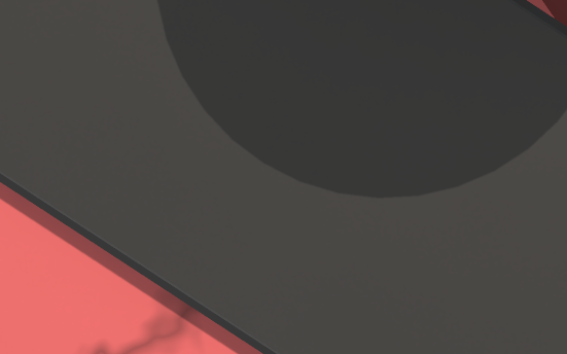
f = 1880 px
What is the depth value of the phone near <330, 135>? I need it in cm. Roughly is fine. It's about 33cm away.
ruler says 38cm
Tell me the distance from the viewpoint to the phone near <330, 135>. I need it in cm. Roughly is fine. It's 38cm away.
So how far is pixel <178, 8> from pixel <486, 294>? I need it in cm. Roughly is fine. It comes to 9cm.
